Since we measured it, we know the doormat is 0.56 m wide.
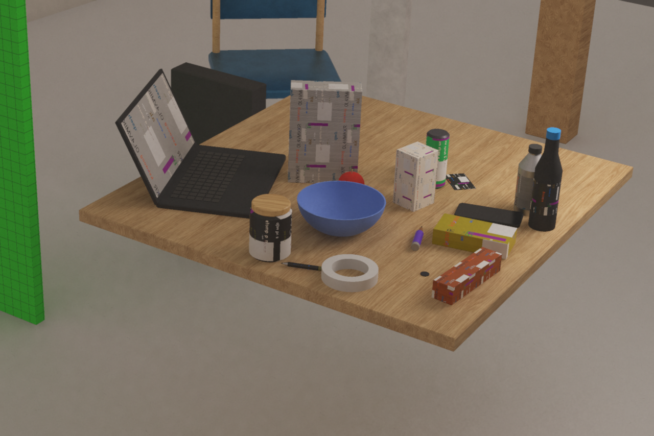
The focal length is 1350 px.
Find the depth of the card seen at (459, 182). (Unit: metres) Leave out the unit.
3.2
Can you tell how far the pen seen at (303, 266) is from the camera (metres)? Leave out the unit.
2.79
